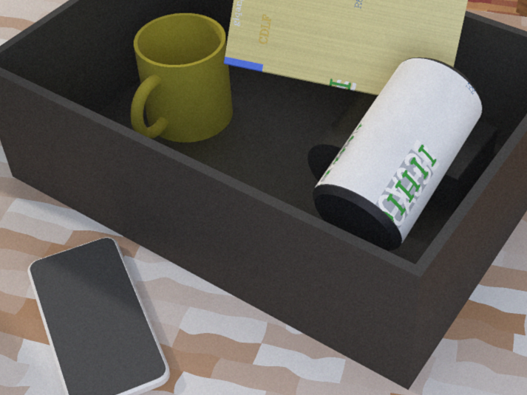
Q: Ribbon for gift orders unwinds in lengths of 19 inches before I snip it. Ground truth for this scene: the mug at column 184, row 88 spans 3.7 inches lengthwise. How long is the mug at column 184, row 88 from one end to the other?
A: 3.7 inches.
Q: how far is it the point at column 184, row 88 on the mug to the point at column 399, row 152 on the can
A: I get 8.2 inches.
